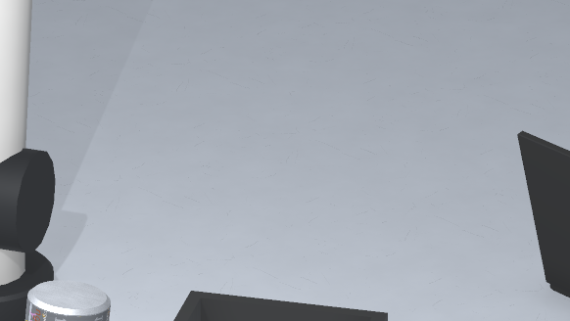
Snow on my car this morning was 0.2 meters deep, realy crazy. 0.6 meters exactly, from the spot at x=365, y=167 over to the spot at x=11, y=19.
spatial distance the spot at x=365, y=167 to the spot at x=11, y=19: 0.6 meters
